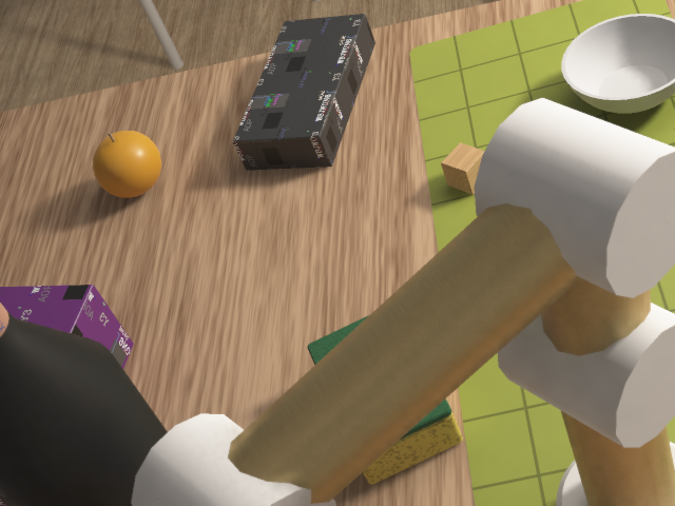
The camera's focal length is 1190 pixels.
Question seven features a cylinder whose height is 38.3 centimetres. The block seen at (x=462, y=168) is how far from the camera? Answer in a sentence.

Along the camera's viewing axis, the block seen at (x=462, y=168) is 94.3 centimetres out.

